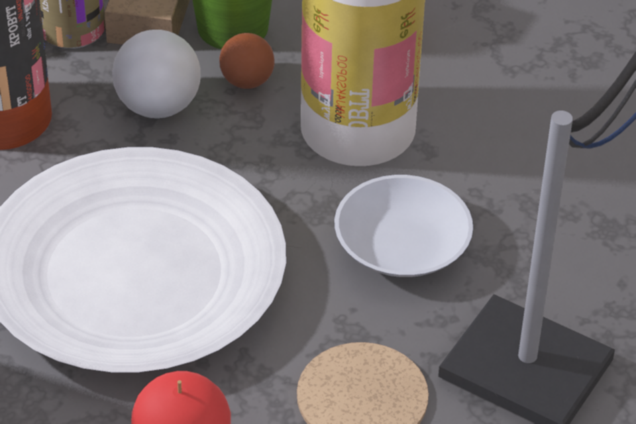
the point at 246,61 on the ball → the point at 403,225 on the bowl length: 0.19 m
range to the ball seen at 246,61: 1.51 m
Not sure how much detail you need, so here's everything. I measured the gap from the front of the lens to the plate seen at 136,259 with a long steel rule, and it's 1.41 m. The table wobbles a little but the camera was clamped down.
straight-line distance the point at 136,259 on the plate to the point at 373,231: 0.17 m
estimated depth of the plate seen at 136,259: 1.41 m
